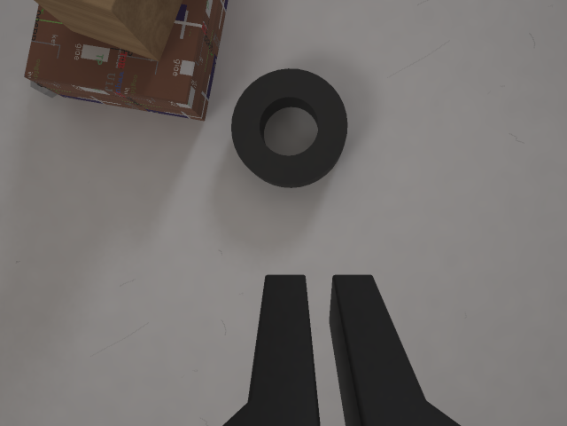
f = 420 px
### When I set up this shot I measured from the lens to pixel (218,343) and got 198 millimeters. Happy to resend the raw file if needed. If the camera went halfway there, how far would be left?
99 millimeters.

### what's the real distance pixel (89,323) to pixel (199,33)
145 millimeters.

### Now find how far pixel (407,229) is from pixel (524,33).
105 millimeters.

